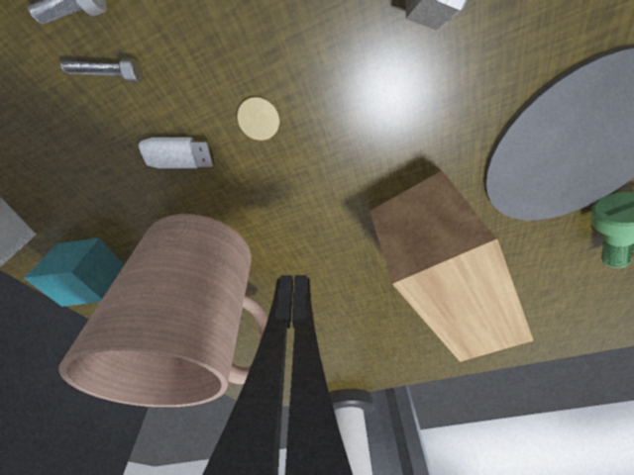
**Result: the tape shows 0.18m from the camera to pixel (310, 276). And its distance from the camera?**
The depth is 0.18m.

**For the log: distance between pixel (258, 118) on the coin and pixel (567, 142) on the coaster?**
0.136m

